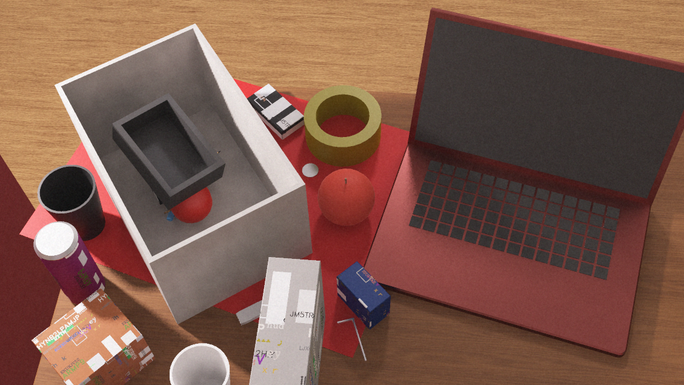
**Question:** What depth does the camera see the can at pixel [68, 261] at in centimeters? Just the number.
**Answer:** 99.4

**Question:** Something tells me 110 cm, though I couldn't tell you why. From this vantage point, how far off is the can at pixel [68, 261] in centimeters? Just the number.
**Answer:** 99.4

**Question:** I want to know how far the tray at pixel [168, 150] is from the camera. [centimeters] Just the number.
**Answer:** 112.2

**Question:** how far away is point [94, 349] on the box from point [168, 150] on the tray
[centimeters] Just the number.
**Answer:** 28.6

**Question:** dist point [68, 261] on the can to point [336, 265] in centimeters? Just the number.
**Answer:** 34.1

